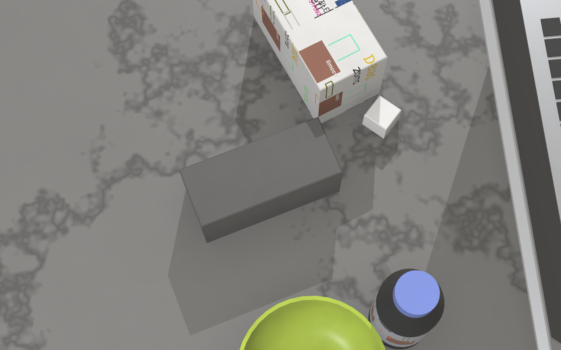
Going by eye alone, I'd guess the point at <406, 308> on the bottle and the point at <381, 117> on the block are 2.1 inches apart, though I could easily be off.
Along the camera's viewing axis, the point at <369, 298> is 29.4 inches out.
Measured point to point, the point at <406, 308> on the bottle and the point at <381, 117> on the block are 7.7 inches apart.
